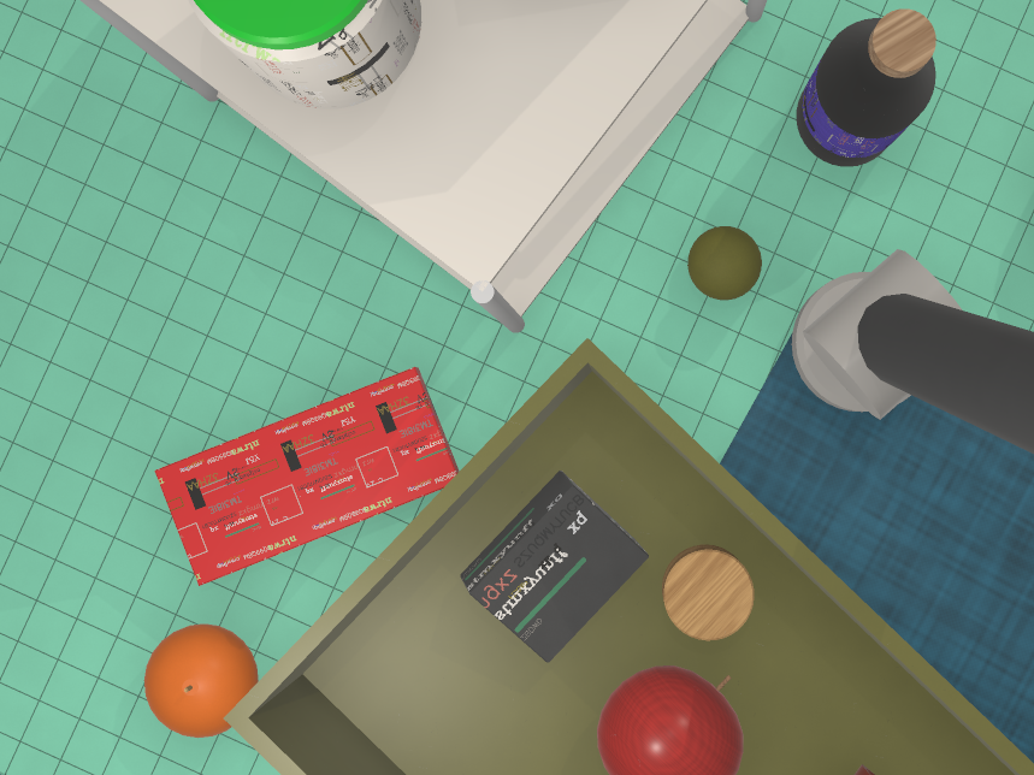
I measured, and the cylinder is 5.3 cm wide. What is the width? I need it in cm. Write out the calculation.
Real span ~ 5.3 cm, as given
No estimate is needed, so the answer is 5.3 cm.
